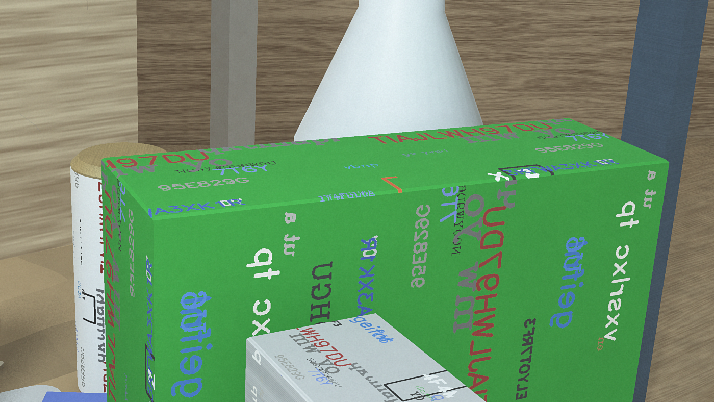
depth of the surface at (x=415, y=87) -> 39 cm
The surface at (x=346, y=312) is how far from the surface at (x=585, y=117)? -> 328 cm
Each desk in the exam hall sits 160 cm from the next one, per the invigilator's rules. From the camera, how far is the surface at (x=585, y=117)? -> 350 cm
